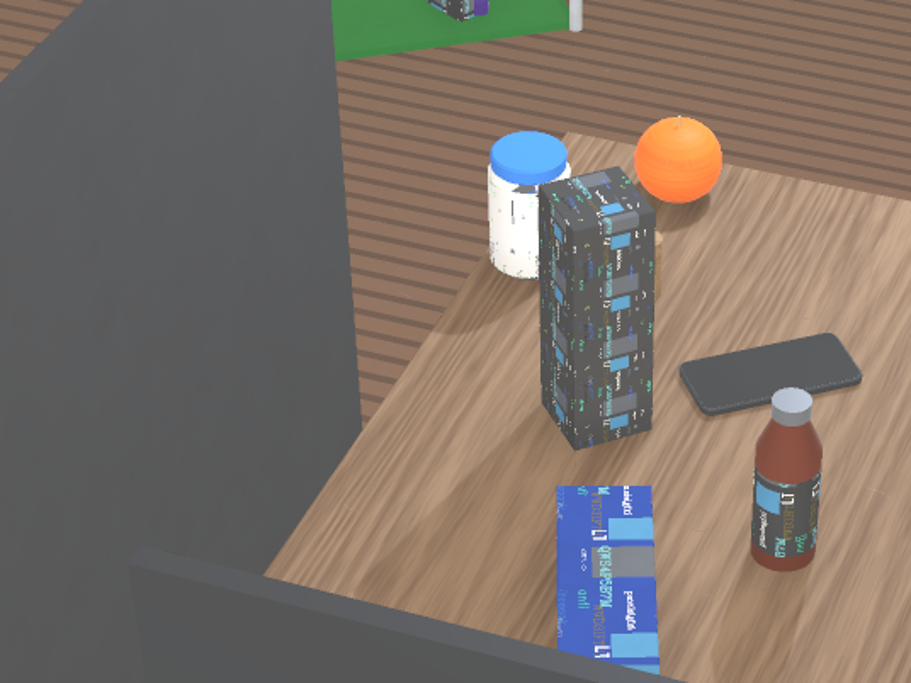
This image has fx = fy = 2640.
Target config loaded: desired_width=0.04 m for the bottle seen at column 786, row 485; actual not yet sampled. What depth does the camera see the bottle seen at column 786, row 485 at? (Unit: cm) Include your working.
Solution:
Actual size ≈ 5.0 cm
Opposite edges: (753, 478), (819, 481)
Size in pixels = √((819 - 753)² + (481 - 478)²) = 66 px
Distance = focal length · actual size / size in pixels = 2640 · 5.0 / 66 = 200.0 cm
